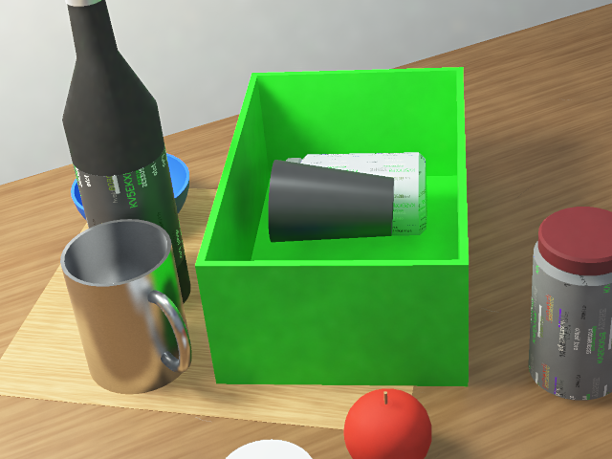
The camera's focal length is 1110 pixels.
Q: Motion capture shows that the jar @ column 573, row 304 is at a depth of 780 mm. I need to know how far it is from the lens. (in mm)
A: 780 mm
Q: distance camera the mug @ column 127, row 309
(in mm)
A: 835 mm
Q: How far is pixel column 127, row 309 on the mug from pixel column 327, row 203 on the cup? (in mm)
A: 192 mm
